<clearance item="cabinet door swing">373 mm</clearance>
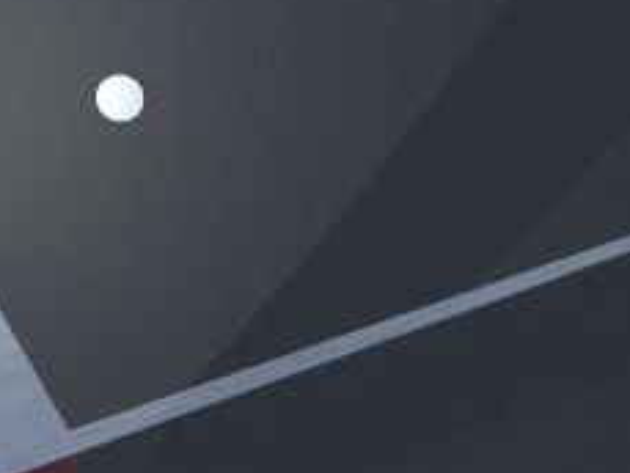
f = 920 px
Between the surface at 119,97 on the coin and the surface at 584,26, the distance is 186 mm.
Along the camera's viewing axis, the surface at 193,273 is 407 mm out.
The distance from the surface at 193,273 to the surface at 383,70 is 119 mm.
